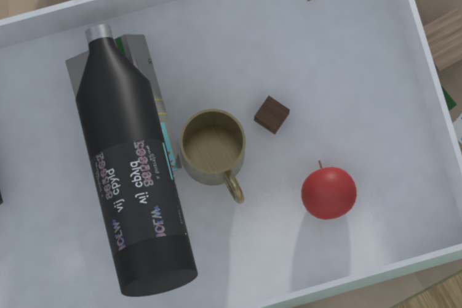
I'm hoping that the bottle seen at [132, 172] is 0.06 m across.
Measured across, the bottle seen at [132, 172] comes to 0.09 m.
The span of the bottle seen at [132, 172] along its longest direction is 0.32 m.
